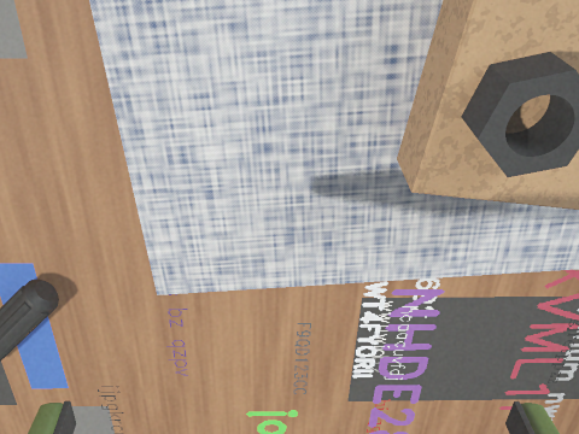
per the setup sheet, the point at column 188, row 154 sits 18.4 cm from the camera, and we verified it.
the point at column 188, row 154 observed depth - 18.4 cm.
